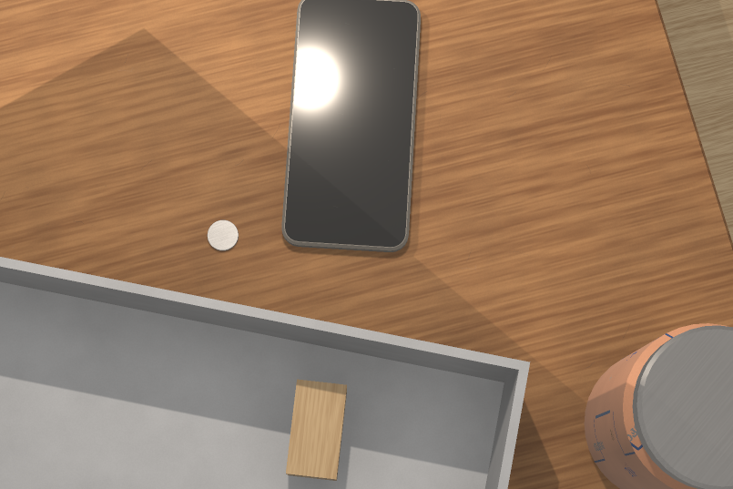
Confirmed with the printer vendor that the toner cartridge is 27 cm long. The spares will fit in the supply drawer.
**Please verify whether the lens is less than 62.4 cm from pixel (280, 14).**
no

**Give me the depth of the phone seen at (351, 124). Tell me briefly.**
Maybe 84.5 cm.

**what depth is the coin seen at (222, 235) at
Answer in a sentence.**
The coin seen at (222, 235) sits about 83.8 cm away.

